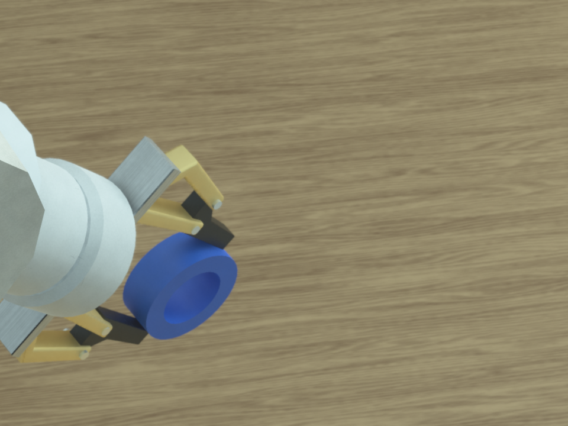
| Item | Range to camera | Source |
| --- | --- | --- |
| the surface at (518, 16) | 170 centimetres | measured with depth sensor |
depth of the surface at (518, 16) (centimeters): 170
